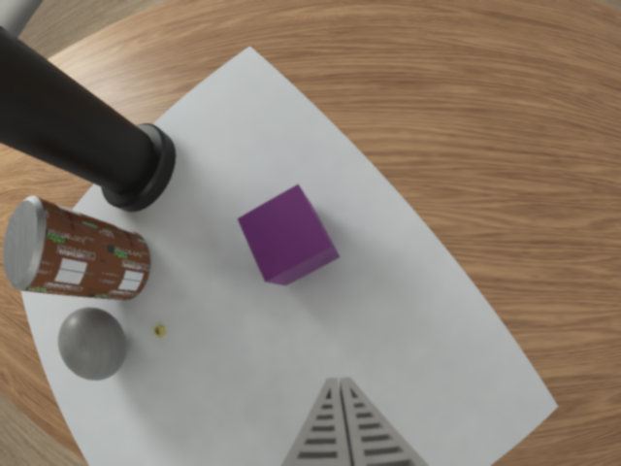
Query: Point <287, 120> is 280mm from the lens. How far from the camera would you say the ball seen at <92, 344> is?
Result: 211mm.
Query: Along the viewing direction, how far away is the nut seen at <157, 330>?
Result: 261mm.
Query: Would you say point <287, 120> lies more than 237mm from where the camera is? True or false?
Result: True.
